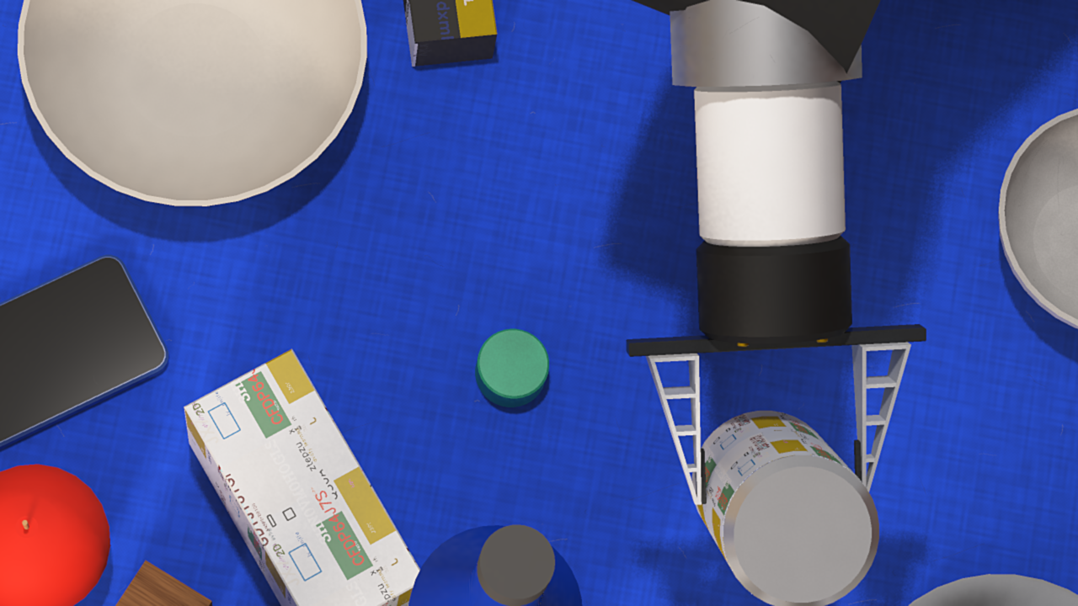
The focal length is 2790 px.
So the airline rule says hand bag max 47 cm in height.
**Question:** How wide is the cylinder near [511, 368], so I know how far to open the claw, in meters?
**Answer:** 0.036

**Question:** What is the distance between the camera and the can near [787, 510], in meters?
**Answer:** 1.162

